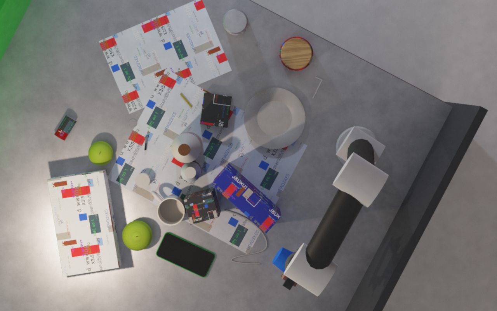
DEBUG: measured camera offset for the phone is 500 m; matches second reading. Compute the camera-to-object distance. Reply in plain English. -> About 499 cm, going by the photo. Is 500 m a typo?
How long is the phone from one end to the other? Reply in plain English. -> It's 15 cm long.
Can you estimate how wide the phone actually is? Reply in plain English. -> Close to 7 cm.
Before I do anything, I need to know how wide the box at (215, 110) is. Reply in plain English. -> Roughly 7 cm.
